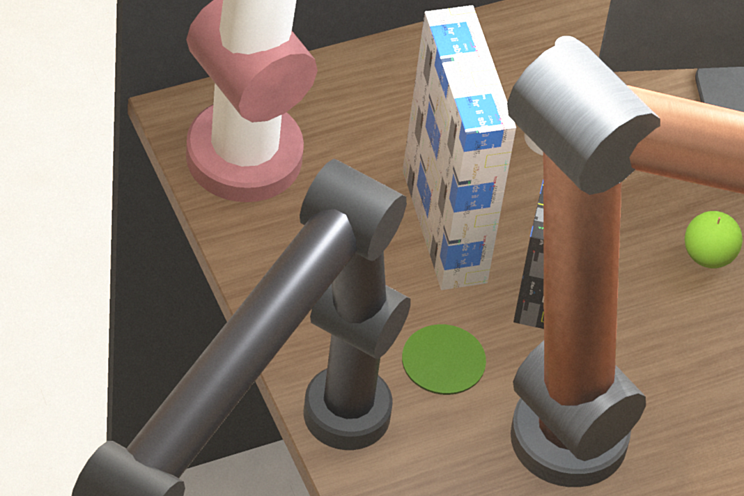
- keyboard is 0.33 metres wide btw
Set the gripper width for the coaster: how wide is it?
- 0.1 metres.
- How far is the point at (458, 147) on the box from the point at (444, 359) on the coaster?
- 0.26 metres.
